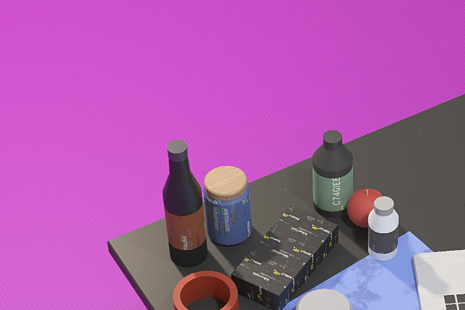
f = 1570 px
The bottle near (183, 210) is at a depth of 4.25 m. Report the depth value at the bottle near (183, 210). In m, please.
It's 4.25 m away.
